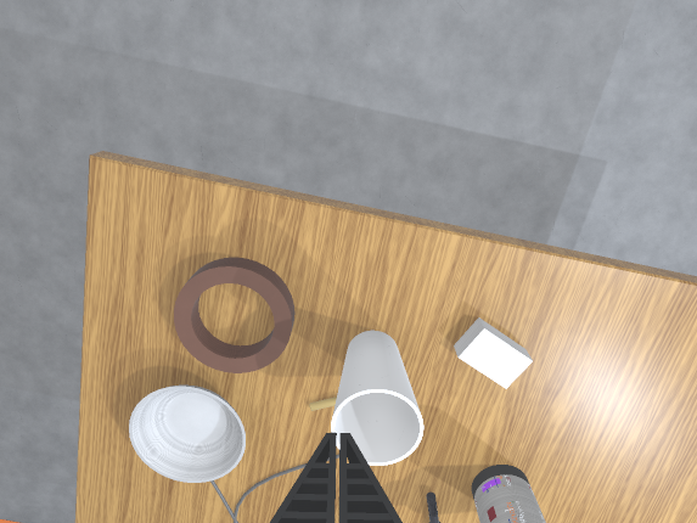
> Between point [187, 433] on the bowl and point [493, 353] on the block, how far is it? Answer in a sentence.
That's roughly 12.6 inches.
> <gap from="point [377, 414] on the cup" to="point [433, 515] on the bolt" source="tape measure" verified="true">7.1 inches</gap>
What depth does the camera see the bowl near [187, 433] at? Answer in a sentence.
The depth is 20.9 inches.
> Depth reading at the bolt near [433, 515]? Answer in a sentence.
That's 21.8 inches.
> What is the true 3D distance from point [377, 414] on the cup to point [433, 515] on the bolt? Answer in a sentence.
It's 7.1 inches.
